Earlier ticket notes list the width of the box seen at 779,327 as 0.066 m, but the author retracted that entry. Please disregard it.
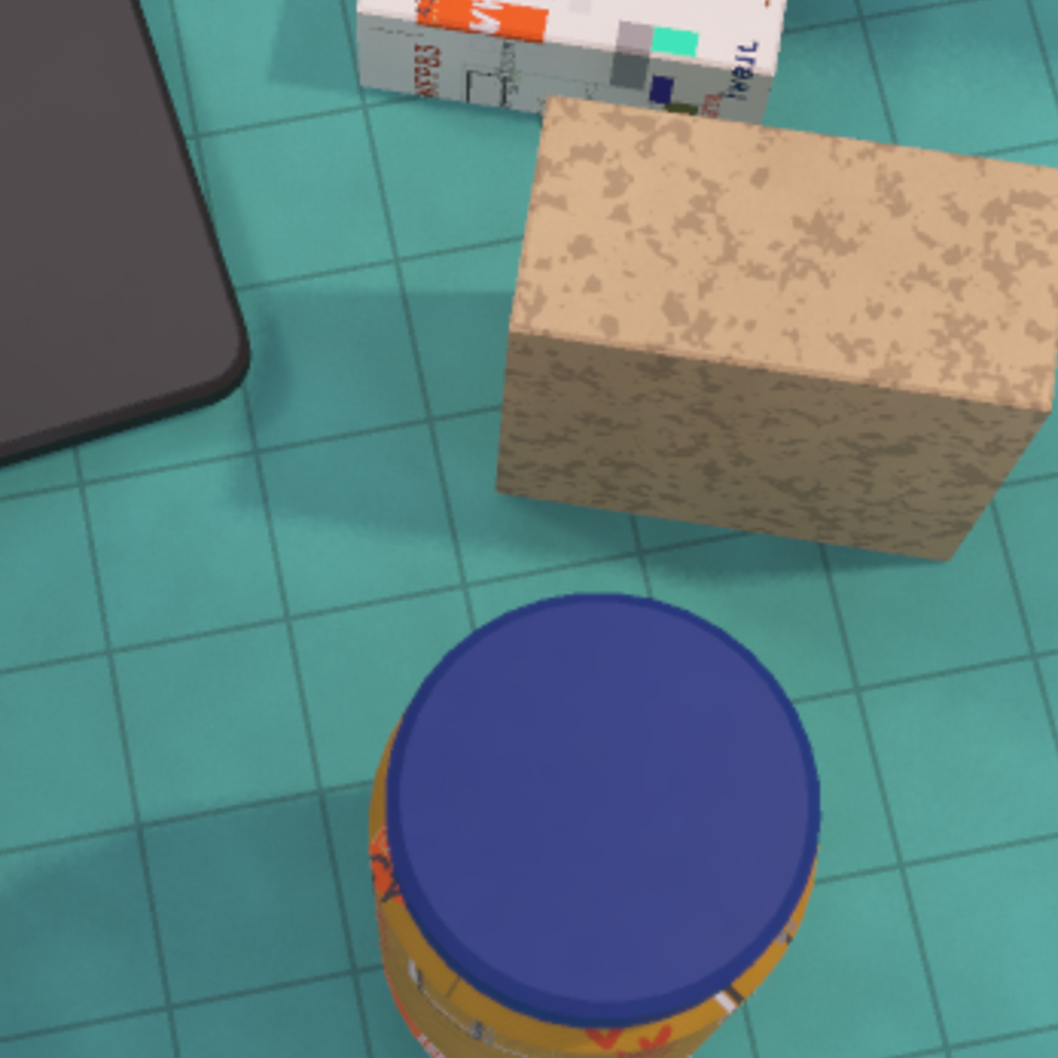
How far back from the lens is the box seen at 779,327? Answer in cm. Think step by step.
Physical span ≈ 8.3 cm
Endpoints: (517, 294), (1054, 372)
Apparent span = √((1054 - 517)² + (372 - 294)²) = 543 px
Focal length ≈ 2410 px
Depth = focal length · physical span / apparent span = 2410 · 8.3 / 543 = 36.8 cm
